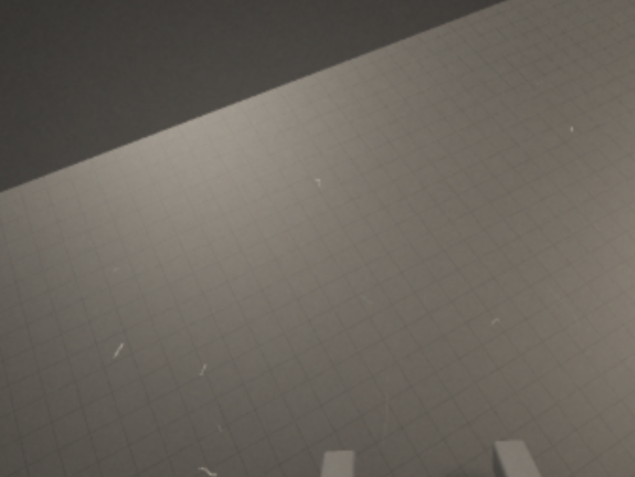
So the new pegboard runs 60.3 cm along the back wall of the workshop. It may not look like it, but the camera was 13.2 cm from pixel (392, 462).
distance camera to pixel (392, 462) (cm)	13.2
